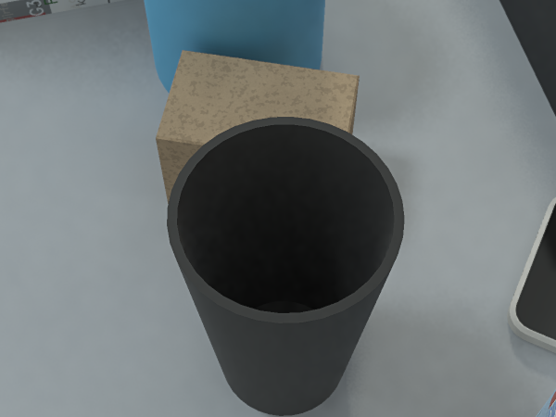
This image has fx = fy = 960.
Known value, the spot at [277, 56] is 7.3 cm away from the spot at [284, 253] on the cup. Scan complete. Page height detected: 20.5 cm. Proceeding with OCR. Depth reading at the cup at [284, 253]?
The distance between the lens and the cup at [284, 253] is 28 cm.

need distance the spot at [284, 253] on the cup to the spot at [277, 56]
Going straight from the spot at [284, 253] on the cup to the spot at [277, 56] covers 7.3 cm.

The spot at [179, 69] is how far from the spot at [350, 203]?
Between the spot at [350, 203] and the spot at [179, 69], the distance is 8.5 cm.

